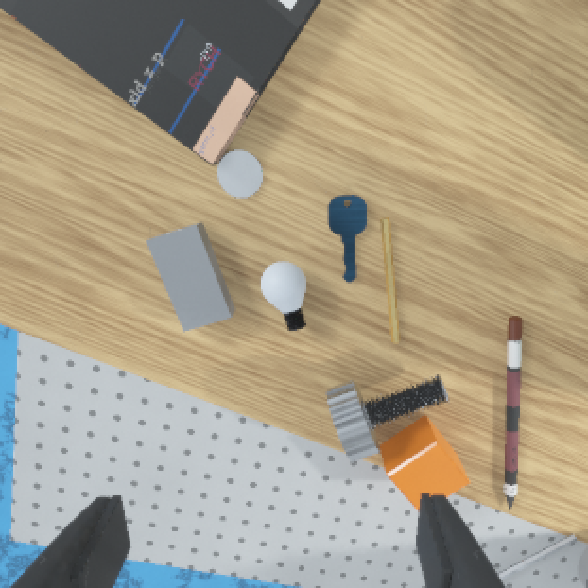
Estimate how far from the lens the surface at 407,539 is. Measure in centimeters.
About 36.2 cm.

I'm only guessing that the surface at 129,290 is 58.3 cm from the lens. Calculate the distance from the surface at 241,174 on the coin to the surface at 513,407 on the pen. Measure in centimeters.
About 22.3 cm, straight-line.

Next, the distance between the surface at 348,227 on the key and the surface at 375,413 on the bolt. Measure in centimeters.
11.1 cm or so.

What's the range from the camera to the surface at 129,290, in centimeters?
I'd estimate 32.7 cm.

